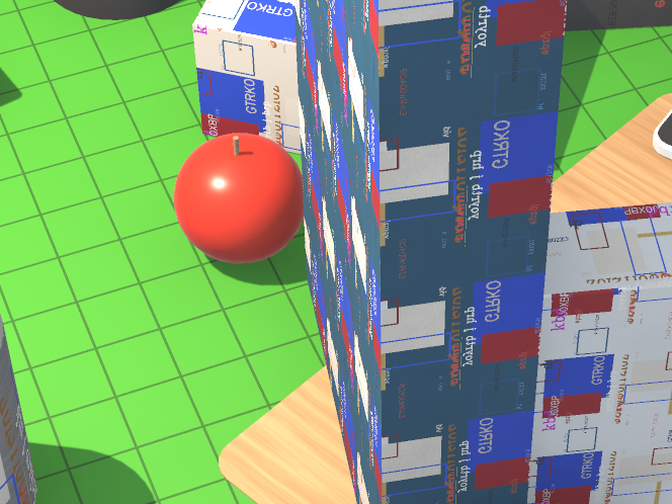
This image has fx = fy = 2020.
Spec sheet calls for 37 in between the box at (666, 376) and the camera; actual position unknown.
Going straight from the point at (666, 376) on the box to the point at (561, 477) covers 2.5 in.
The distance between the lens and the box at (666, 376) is 28.5 in.
